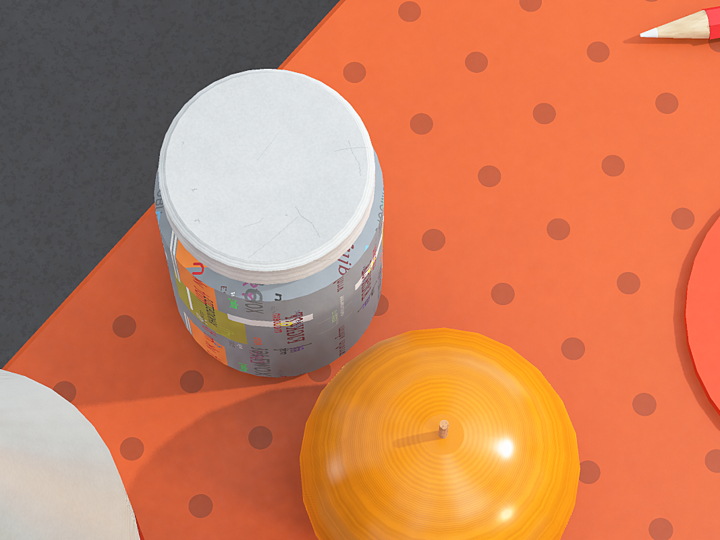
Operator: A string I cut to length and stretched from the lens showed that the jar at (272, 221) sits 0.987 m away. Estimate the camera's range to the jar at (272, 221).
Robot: 0.987 m
